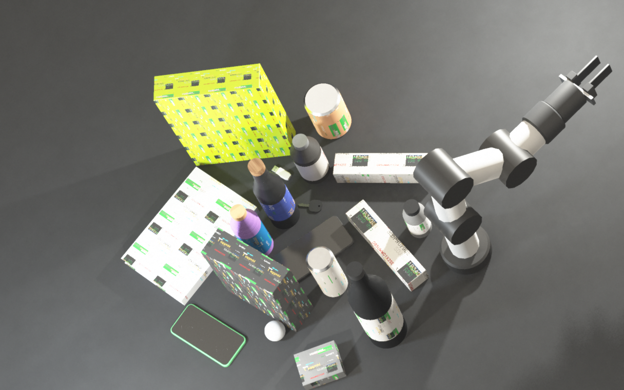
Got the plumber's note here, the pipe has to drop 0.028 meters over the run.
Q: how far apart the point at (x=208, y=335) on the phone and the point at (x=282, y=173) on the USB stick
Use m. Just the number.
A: 0.36
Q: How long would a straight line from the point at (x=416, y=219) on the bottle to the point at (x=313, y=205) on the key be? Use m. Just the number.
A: 0.24
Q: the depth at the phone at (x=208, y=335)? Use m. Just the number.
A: 3.69
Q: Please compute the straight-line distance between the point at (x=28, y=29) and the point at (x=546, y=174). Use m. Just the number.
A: 1.18
